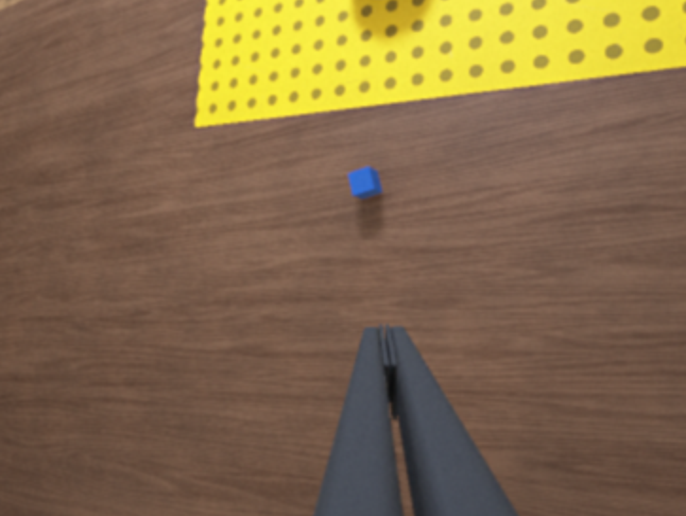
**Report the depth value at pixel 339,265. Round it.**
Roughly 18 inches

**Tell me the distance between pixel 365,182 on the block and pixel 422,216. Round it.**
Roughly 2 inches

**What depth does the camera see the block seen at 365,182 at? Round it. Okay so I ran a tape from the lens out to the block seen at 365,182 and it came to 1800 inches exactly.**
Roughly 17 inches. The 1800 inches figure must have the wrong number or unit.

